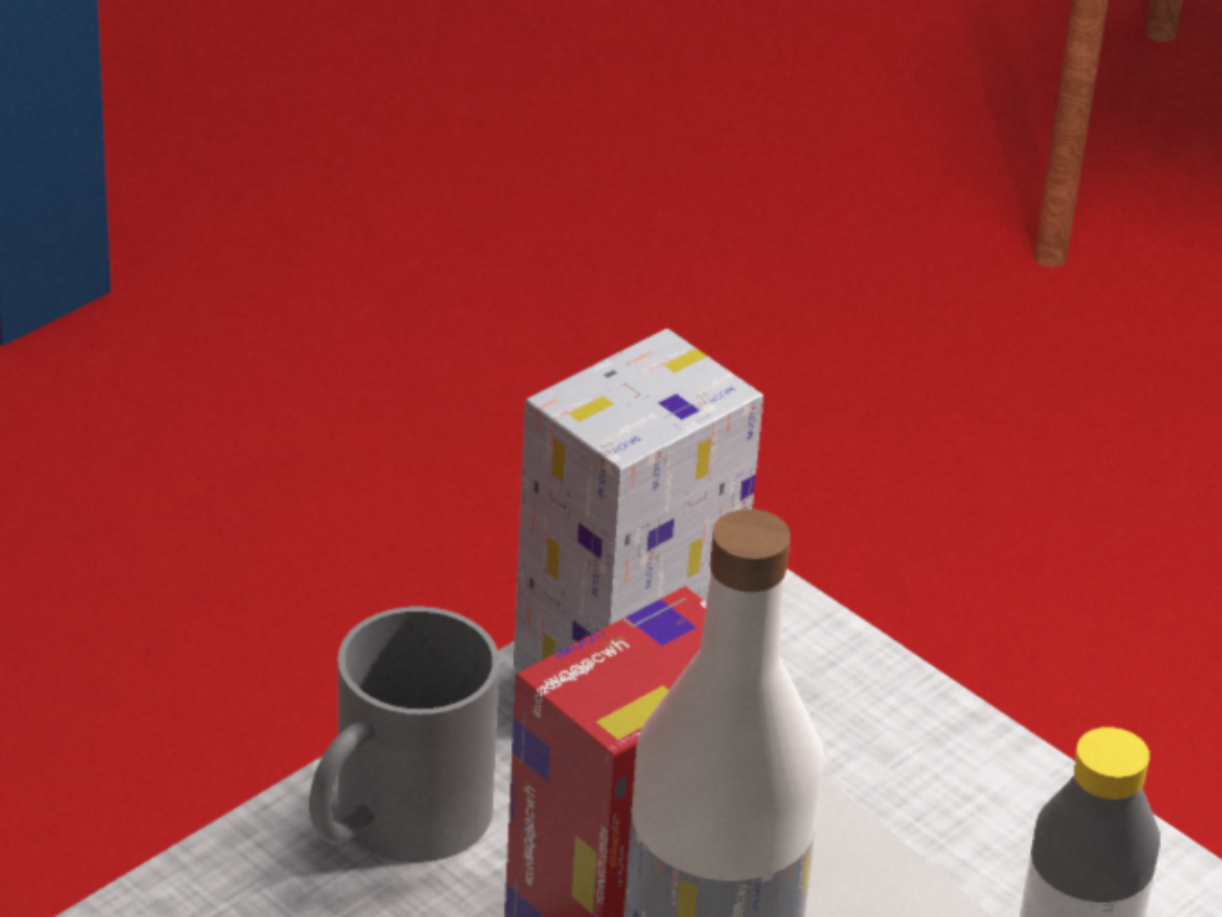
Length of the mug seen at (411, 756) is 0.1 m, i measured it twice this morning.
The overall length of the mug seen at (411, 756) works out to 0.1 m.
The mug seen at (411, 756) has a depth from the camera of 1.5 m.
